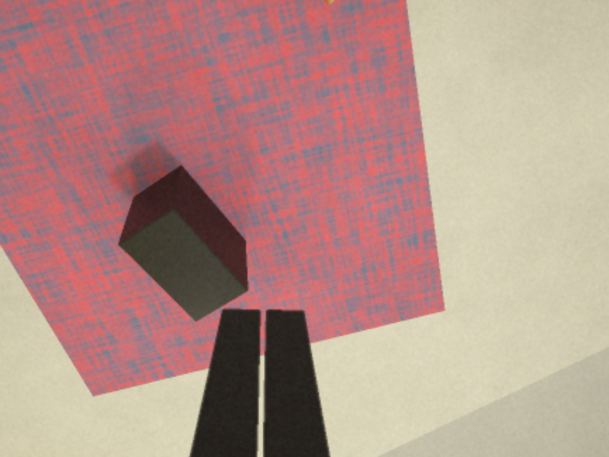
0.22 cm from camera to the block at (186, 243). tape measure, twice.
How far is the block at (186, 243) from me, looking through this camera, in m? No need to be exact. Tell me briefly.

It looks closer to 0.22 m, so I'd double-check that 0.22 cm.

